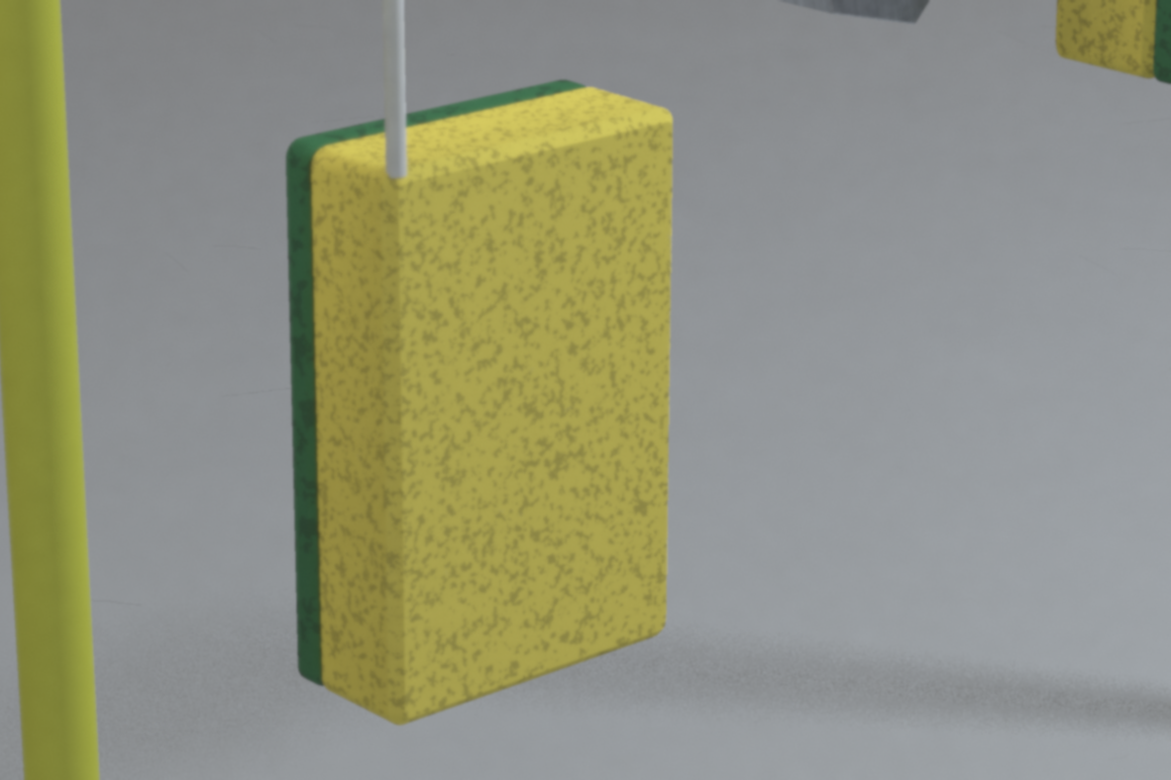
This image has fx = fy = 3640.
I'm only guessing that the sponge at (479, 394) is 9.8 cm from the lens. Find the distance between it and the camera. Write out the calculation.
True size ≈ 10.2 cm
Edges: (477, 98), (492, 693)
Size in the image = sqrt((492 - 477)^2 + (693 - 98)^2) = 595 px
Distance = focal length * true size / size in the image = 3640 * 10.2 / 595 = 62.4 cm
